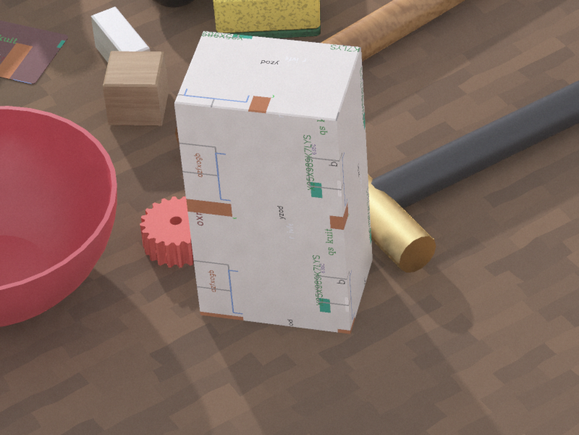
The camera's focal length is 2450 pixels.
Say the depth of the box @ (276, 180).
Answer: 1.38 m.
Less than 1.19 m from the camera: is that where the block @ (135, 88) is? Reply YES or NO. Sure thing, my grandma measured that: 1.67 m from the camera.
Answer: NO.
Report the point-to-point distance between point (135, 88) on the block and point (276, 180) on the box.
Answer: 0.24 m.
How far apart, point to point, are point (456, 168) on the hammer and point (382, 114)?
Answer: 0.1 m.
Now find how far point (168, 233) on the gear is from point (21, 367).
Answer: 0.13 m.
